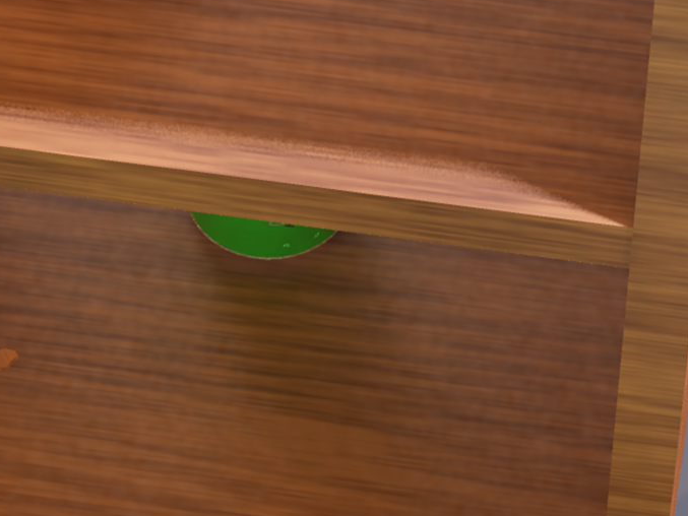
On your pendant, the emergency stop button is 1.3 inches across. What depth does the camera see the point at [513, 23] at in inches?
45.2 inches
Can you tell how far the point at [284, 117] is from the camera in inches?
44.5 inches
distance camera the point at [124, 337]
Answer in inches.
54.1 inches
